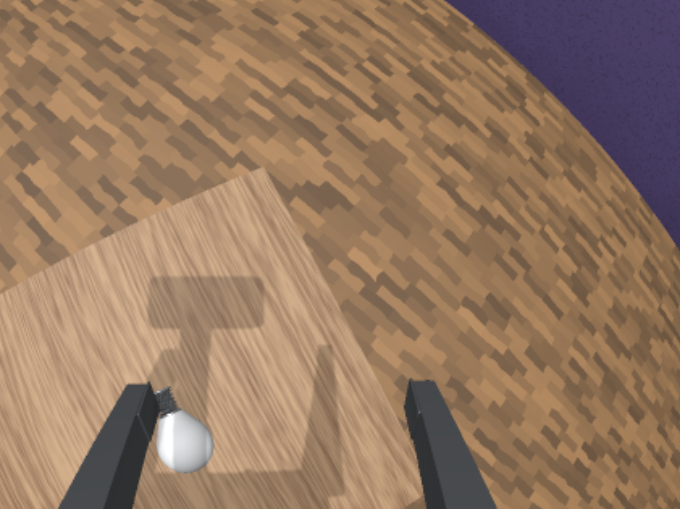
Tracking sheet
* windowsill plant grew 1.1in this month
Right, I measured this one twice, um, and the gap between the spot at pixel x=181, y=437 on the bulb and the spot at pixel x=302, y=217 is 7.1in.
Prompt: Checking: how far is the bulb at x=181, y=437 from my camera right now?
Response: around 9.1in

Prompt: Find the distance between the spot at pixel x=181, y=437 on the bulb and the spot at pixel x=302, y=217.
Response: 7.1in

